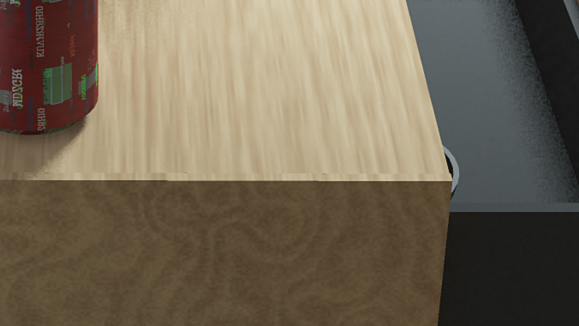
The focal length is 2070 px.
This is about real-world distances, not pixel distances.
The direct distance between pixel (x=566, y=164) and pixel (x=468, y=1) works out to 20 cm.
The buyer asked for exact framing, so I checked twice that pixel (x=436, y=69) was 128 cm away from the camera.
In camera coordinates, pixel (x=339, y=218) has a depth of 100 cm.
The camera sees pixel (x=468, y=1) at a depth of 136 cm.
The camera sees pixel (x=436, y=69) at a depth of 128 cm.
